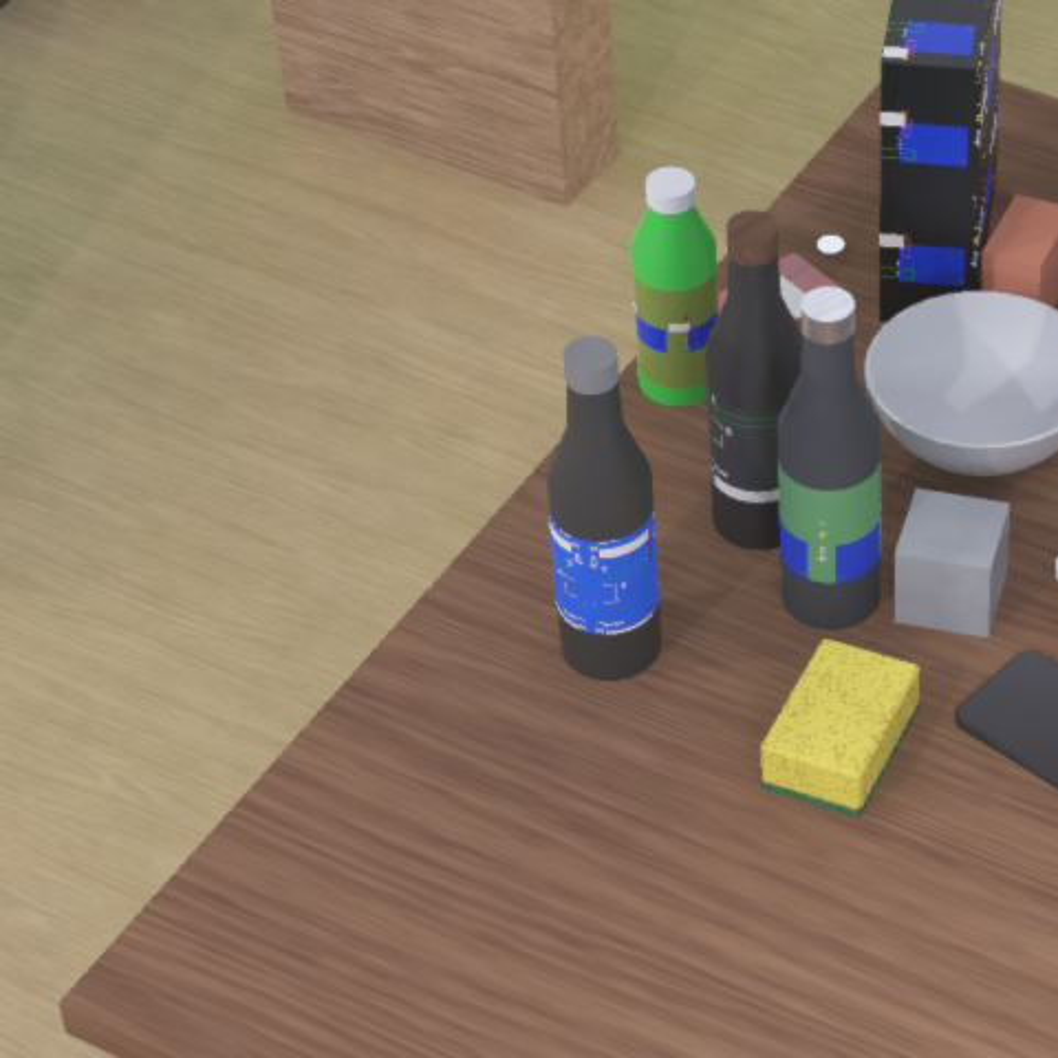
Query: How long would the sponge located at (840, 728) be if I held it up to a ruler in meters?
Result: about 0.1 m
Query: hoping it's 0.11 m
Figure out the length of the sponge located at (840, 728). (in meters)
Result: about 0.1 m
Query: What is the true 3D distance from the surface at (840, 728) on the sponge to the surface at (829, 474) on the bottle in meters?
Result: about 0.15 m
